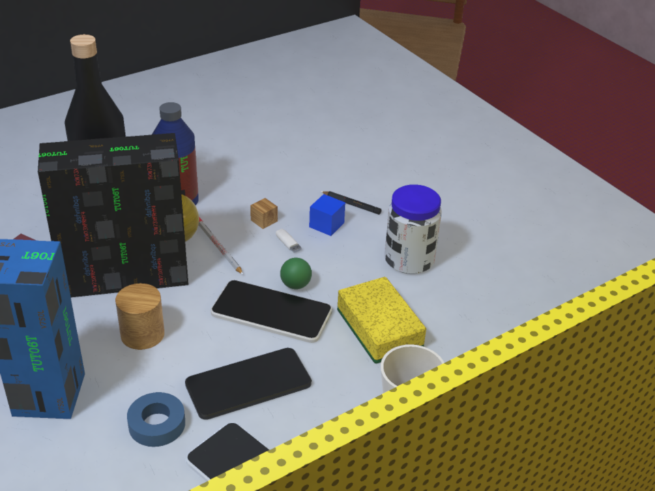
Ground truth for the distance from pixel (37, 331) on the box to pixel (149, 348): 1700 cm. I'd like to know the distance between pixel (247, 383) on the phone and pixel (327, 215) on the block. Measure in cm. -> 31.7 cm.
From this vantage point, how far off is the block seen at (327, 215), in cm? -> 133 cm.
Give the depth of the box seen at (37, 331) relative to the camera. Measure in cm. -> 98.2 cm.
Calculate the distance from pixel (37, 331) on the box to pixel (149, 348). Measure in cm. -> Roughly 20.2 cm. The 1700 cm figure must have the wrong number or unit.
